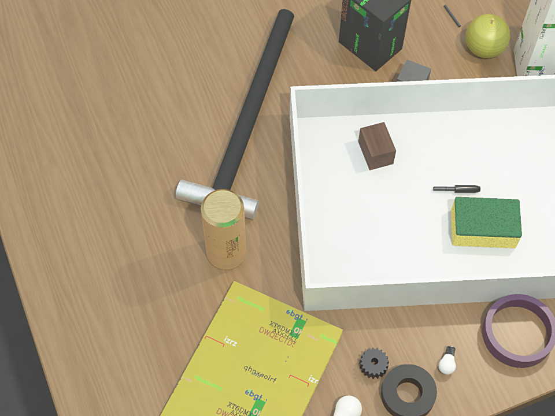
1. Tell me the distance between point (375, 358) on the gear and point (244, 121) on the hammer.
0.38 m.
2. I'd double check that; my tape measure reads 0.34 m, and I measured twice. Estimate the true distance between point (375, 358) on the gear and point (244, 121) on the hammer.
0.34 m.
